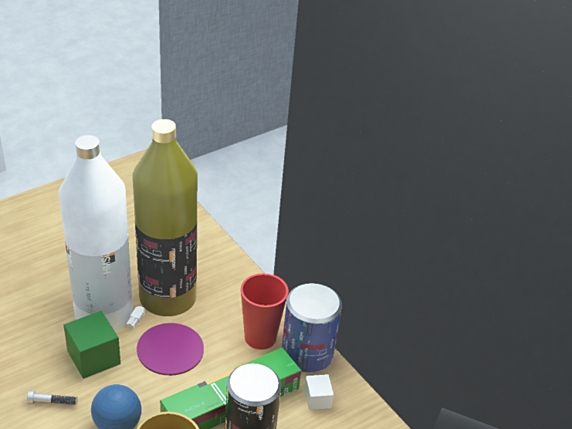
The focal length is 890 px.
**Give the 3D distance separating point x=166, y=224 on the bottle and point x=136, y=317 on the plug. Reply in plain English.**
Measured point to point, point x=166, y=224 on the bottle and point x=136, y=317 on the plug are 0.6 ft apart.

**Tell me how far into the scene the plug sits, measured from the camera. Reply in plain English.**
The plug is at a depth of 4.3 ft.

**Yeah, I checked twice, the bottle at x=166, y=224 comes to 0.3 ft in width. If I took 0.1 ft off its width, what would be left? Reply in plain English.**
It works out to 0.2 ft.

